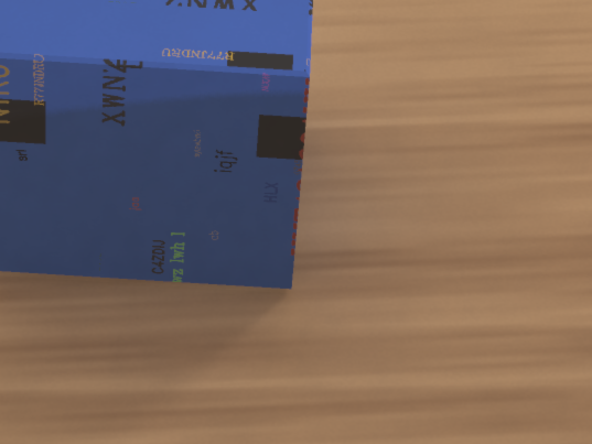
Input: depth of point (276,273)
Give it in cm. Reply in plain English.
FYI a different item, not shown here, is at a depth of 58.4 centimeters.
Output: Maybe 71.5 centimeters.
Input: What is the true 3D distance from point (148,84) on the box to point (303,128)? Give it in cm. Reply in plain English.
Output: I get 3.2 centimeters.
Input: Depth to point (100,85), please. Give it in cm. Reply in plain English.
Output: Close to 67.2 centimeters.
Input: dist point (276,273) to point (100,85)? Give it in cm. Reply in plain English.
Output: About 6.6 centimeters apart.
